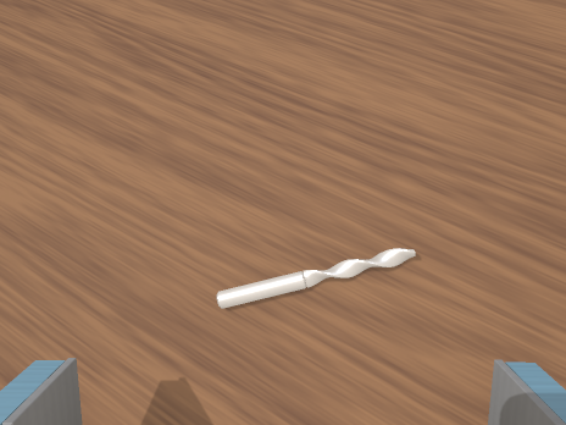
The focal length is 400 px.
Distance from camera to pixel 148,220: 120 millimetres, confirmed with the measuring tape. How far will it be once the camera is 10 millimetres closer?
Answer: Going by the figure you gave, it's 110 millimetres.
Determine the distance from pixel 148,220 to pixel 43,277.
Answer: Straight line: 35 millimetres.
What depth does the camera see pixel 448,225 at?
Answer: The camera is 106 millimetres from pixel 448,225.
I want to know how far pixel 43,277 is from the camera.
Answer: 118 millimetres from the camera.
